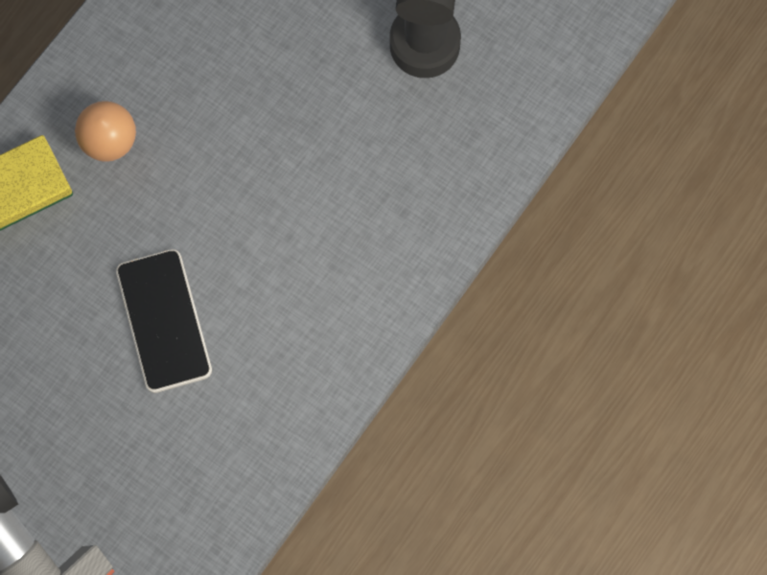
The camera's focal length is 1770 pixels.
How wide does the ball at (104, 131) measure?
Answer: ~0.07 meters
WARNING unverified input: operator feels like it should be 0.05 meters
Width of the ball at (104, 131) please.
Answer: ~0.07 meters
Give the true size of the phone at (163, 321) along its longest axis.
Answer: ~0.15 meters
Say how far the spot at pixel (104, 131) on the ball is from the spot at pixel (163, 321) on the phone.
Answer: ~0.22 meters
